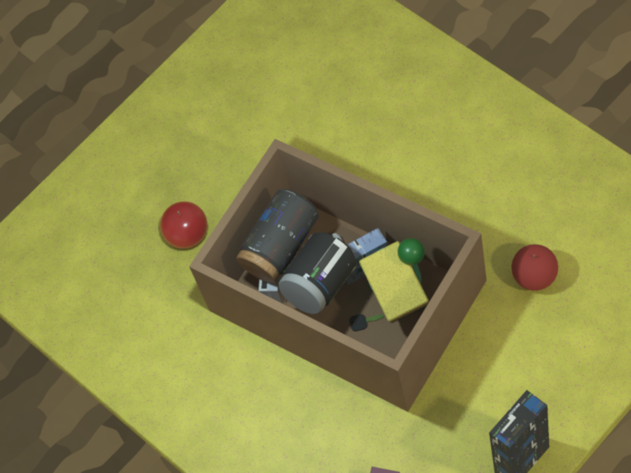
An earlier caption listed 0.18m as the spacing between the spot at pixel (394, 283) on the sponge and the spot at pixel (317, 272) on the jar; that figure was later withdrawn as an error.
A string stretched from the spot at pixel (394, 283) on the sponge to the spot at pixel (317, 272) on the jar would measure 0.13m.
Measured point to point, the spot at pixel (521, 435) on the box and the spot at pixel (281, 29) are 0.96m apart.
